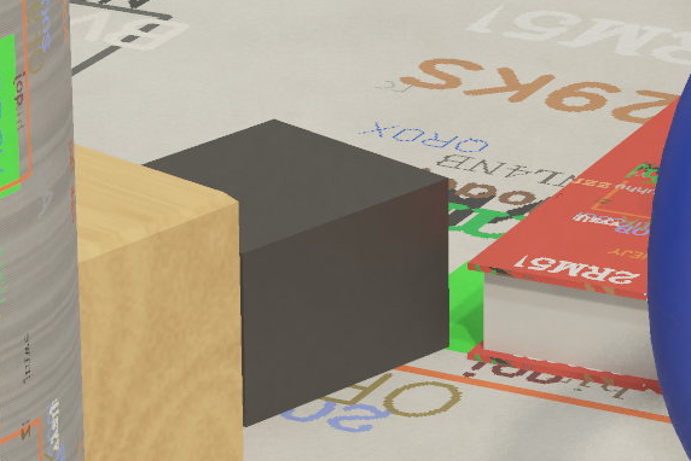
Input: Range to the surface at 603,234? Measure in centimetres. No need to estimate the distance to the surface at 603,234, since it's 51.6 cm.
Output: 51.6 cm.
